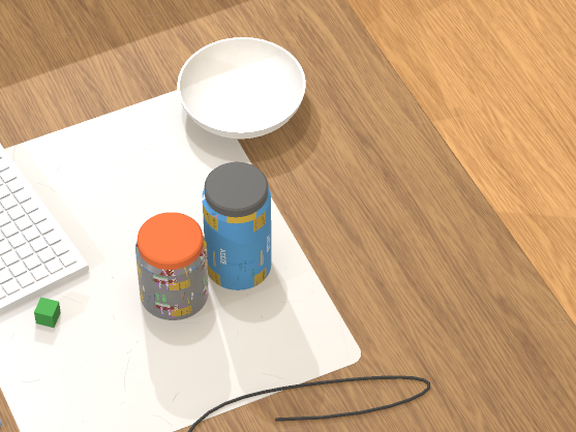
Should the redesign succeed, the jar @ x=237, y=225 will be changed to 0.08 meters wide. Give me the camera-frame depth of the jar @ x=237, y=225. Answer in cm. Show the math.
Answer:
True size ≈ 7.5 cm
Edge pixels: (204, 226), (270, 225)
Size in the image = √((270 - 204)² + (226 - 225)²) = 66 px
Focal length ≈ 1960 px
Depth = focal length × true size / size in the image = 1960 × 7.5 / 66 = 222.7 cm
